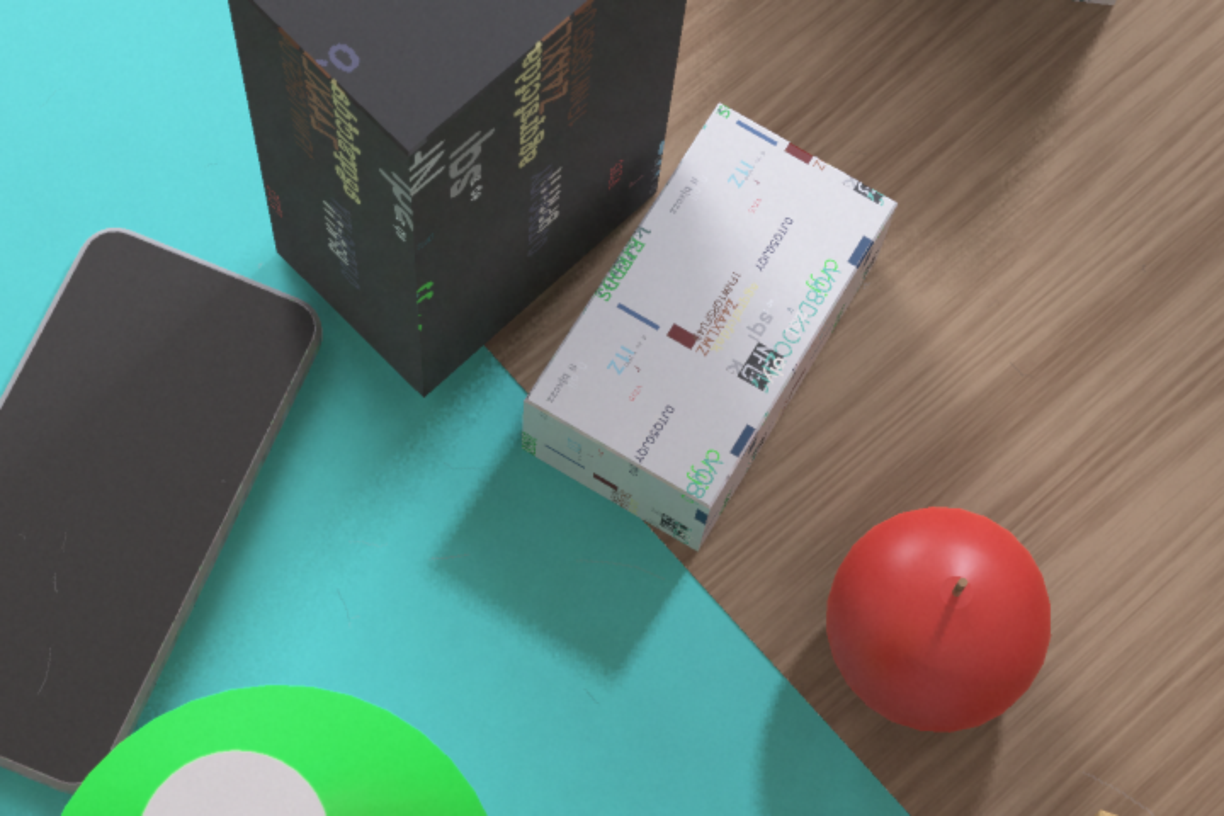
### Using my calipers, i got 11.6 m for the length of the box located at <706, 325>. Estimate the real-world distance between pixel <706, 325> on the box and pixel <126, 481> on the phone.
Approximately 17.2 centimeters.

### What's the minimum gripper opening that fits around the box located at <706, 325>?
6.3 centimeters

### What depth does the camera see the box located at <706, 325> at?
Around 72.3 centimeters.

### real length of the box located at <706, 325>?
That 11.6 m doesn't fit this picture. I'd estimate 11.6 centimeters.

